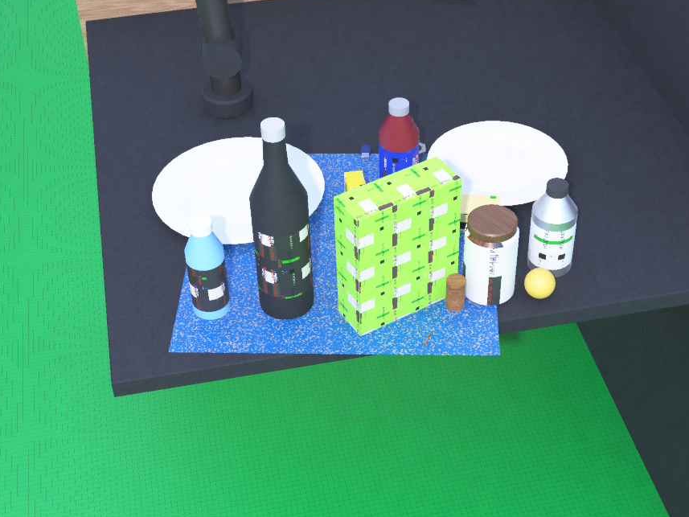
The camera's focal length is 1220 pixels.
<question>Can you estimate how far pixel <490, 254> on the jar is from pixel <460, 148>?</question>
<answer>About 0.37 meters apart.</answer>
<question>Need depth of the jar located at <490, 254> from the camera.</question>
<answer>Maybe 1.63 meters.</answer>
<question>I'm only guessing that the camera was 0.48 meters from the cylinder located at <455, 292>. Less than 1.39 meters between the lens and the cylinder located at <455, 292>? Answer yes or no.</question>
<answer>no</answer>
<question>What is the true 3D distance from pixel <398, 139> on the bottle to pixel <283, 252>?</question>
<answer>Estimated: 0.3 meters.</answer>
